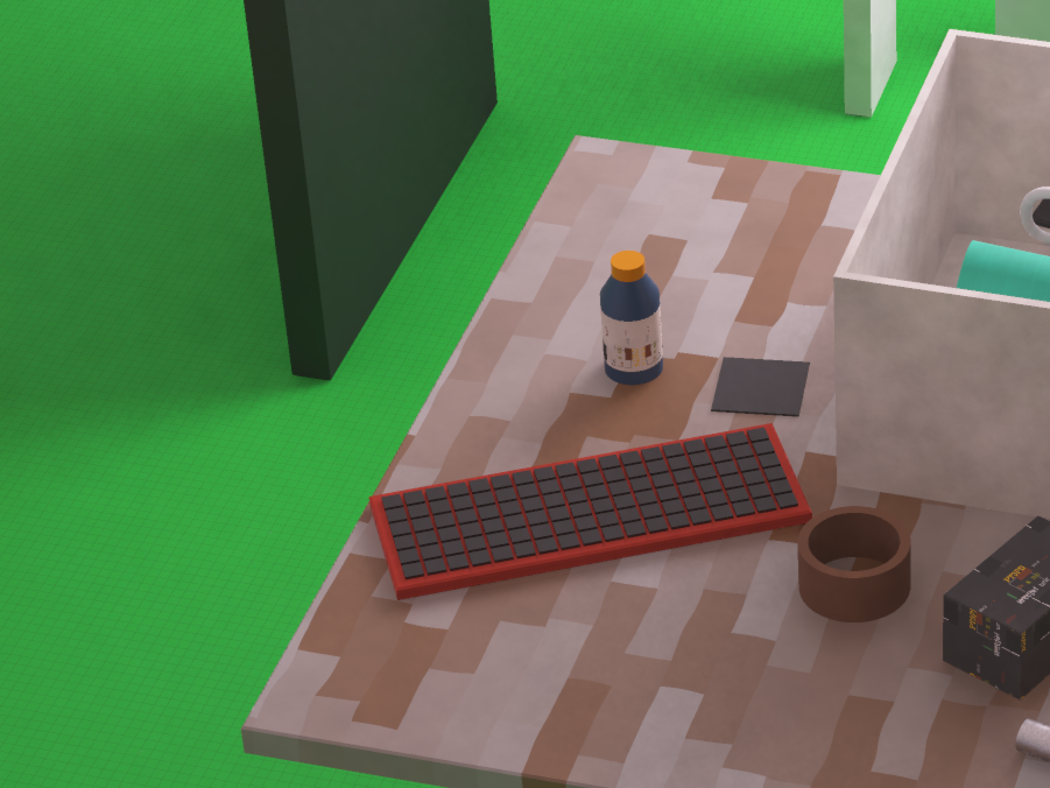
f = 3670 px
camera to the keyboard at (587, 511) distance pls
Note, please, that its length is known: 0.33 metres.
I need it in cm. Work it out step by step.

Physical size ≈ 33.0 cm (from the question)
Endpoints: (382, 548), (792, 471)
Size in the image = √((792 − 382)² + (548 − 471)²) = 417 px
Depth = focal length × physical size / size in the image = 3670 × 33.0 / 417 = 290.4 cm
